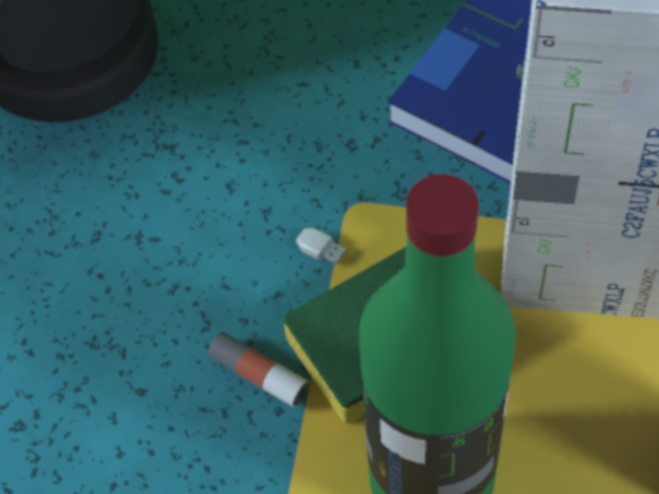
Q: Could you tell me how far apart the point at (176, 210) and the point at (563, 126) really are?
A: My estimate is 31.8 cm.
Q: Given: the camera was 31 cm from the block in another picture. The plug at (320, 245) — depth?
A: The camera is 89.1 cm from the plug at (320, 245).
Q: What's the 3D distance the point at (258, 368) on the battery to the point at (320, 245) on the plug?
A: Just about 10 cm.
